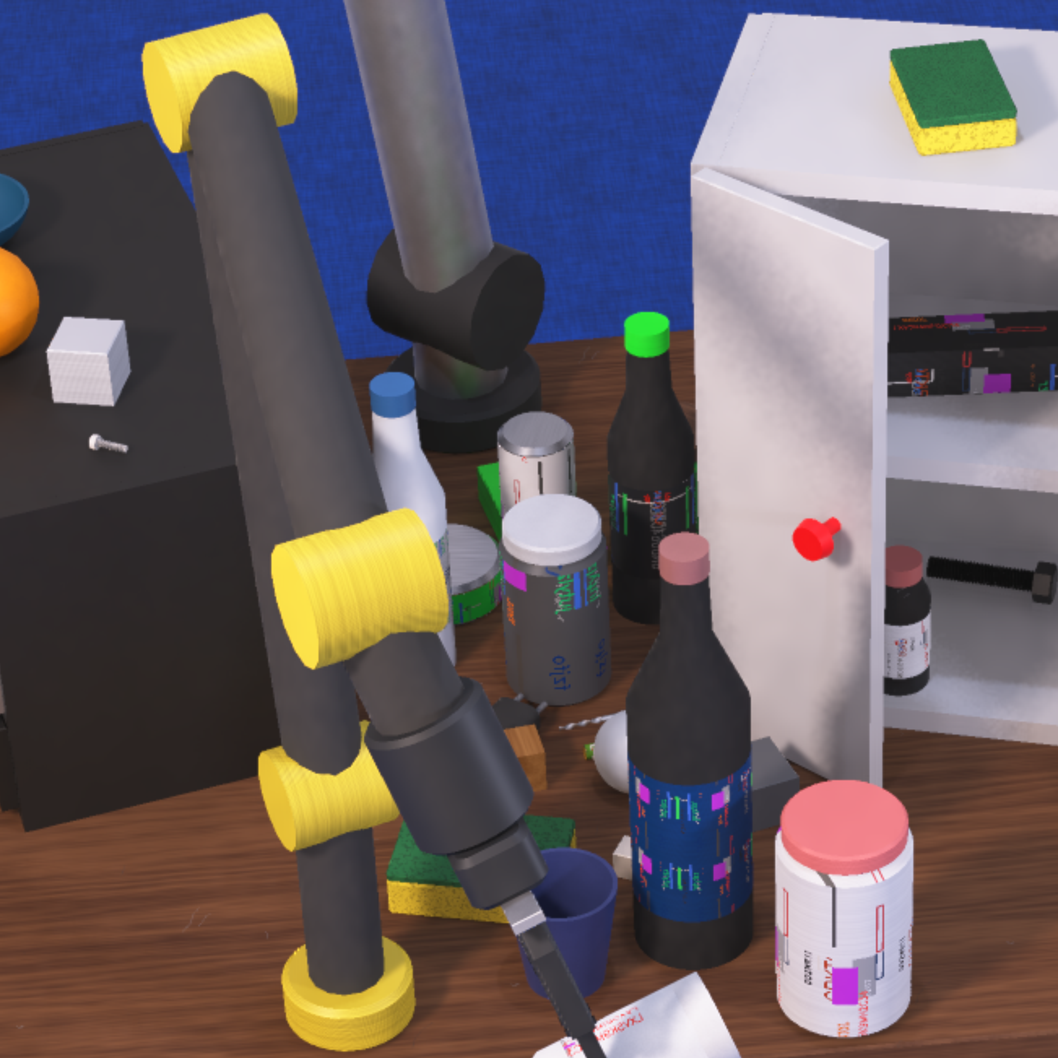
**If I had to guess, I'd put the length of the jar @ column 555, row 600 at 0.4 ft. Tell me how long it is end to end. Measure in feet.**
0.5 ft

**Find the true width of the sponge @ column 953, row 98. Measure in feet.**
0.2 ft

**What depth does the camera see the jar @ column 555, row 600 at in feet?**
8.8 ft

